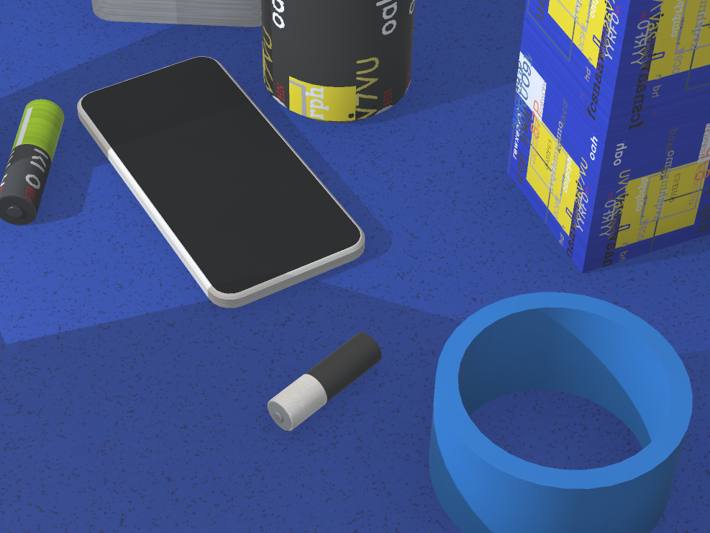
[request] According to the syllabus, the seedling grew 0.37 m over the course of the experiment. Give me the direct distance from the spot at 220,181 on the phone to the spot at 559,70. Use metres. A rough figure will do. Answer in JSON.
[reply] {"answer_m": 0.16}
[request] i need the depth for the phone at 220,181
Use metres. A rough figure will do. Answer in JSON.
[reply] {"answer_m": 0.68}
